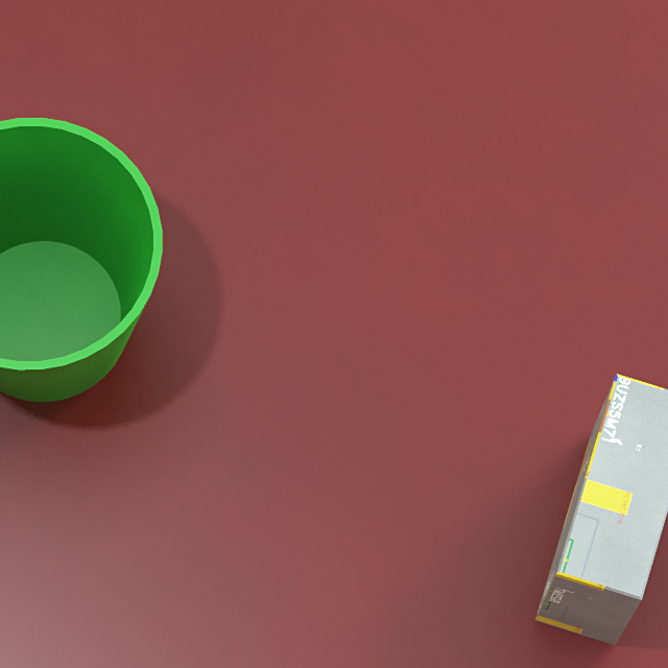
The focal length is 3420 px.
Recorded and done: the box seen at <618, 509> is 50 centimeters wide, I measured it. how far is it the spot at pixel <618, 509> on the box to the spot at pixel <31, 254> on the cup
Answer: Roughly 24.3 centimeters in a straight line.
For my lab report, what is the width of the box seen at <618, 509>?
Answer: Roughly 3.1 centimeters. The 50 centimeters figure must have the wrong number or unit.
